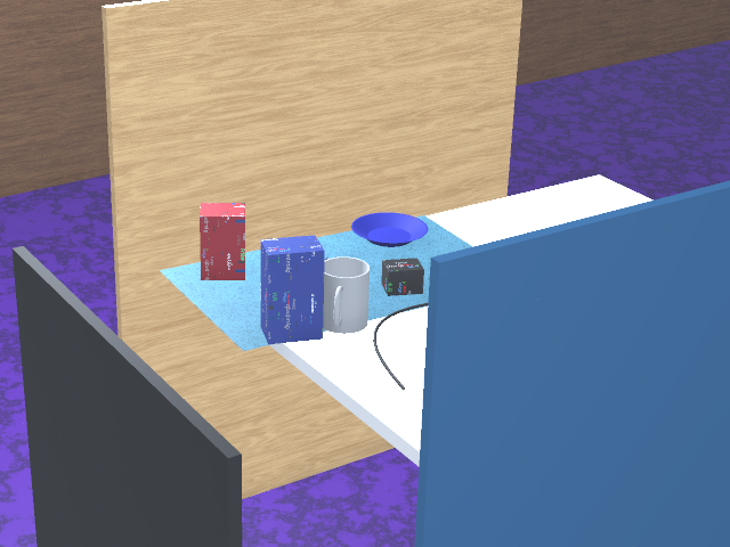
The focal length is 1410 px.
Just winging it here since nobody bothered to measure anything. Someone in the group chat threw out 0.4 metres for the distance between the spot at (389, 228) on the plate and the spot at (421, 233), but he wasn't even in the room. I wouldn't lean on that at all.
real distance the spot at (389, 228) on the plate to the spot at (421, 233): 0.08 metres
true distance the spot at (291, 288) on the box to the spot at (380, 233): 0.5 metres
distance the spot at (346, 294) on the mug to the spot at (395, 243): 0.36 metres
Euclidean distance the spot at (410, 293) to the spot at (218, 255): 0.36 metres
